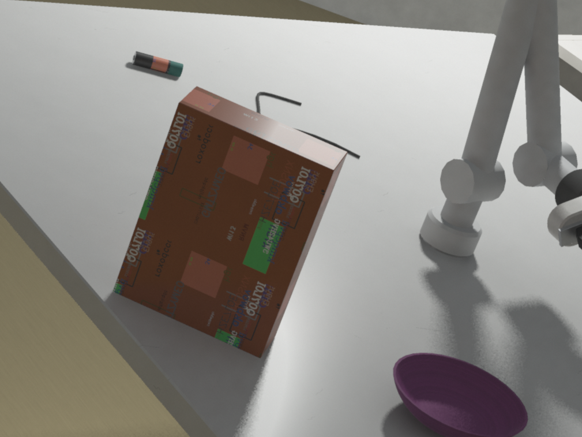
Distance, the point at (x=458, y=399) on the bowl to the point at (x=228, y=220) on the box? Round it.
0.3 m
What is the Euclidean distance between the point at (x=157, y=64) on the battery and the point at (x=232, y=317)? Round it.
0.7 m
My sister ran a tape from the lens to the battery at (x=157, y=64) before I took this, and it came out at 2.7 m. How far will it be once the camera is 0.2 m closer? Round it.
2.5 m
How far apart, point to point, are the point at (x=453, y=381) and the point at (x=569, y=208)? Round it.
0.3 m
